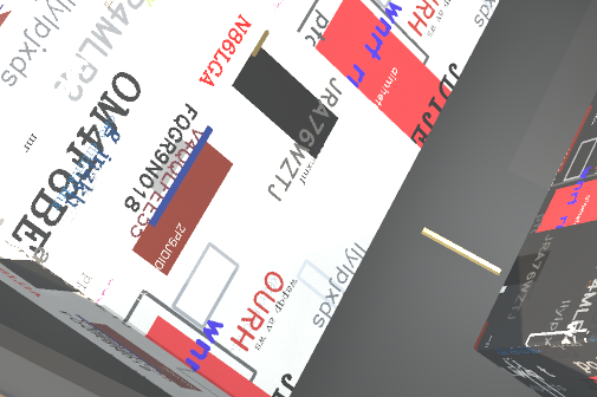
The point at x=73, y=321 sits 45.8 cm from the camera.
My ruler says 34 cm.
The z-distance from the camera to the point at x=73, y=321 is 34 cm.
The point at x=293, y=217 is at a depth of 33.8 cm.
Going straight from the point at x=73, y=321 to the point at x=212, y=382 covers 4.5 cm.
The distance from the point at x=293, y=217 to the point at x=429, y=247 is 6.6 cm.
